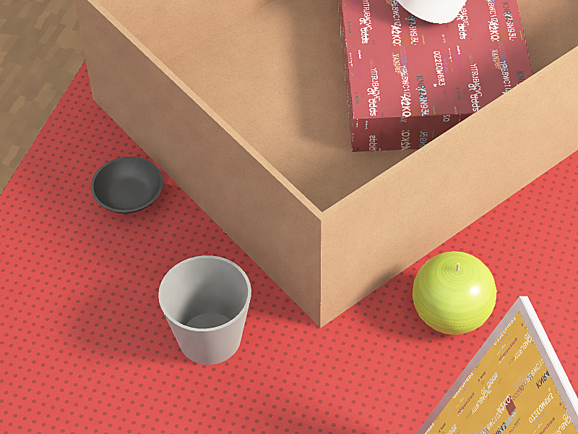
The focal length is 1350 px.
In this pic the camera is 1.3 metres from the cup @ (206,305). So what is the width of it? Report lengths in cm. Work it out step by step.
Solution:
Depth = 130.0 cm (given)
Edge pixels: (170, 326), (250, 288)
Apparent size = sqrt((250 - 170)^2 + (326 - 288)^2) = 89 px
Real size = depth * apparent size / focal length = 130.0 * 89 / 1350 = 8.6 cm
